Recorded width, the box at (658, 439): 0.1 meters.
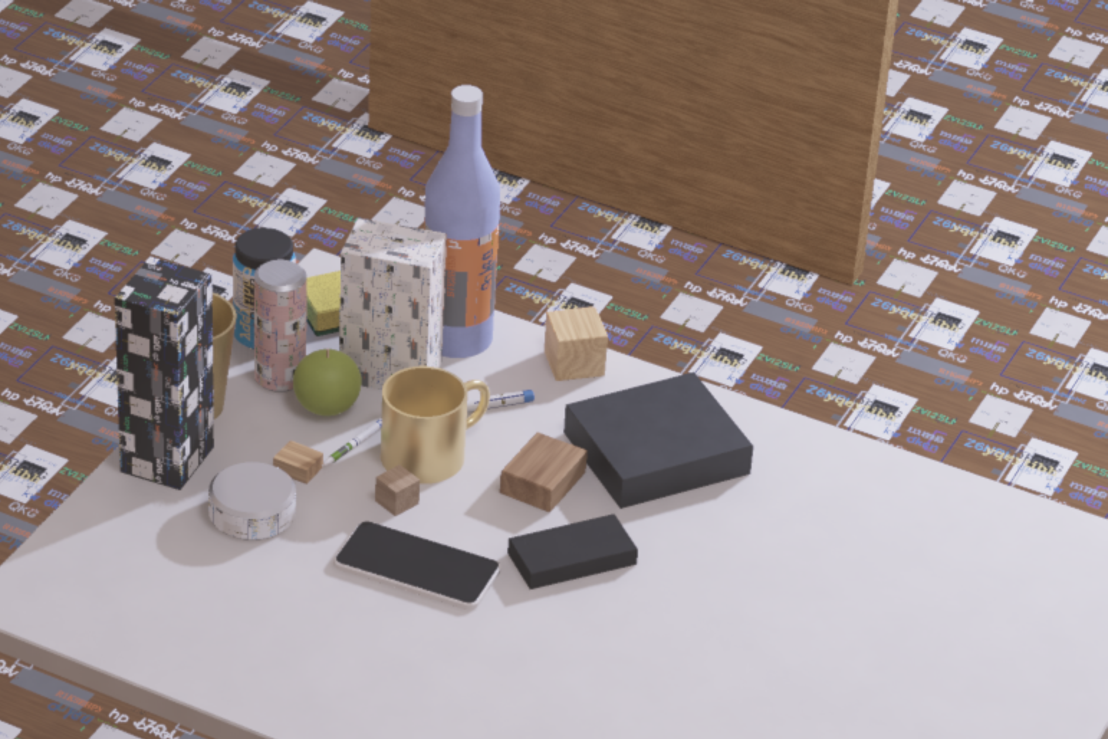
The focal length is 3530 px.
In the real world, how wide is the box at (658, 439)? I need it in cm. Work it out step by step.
True span = 10.0 cm (from the question)
No estimate is needed, so the answer is 10.0 cm.
